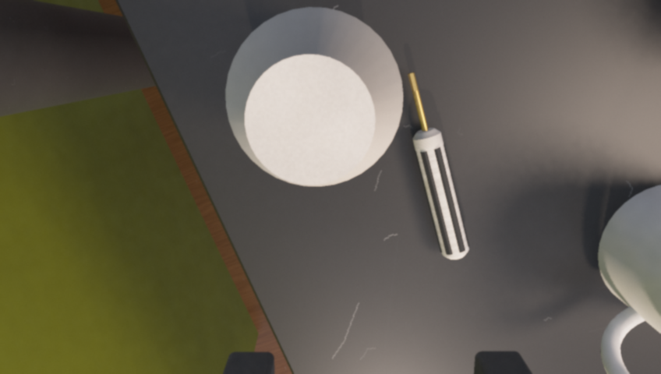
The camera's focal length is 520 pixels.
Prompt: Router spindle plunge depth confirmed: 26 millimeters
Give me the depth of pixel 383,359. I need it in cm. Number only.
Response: 33.5

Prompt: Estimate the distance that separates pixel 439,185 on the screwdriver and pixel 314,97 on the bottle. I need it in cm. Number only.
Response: 18.5

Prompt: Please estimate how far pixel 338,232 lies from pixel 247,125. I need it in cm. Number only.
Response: 20

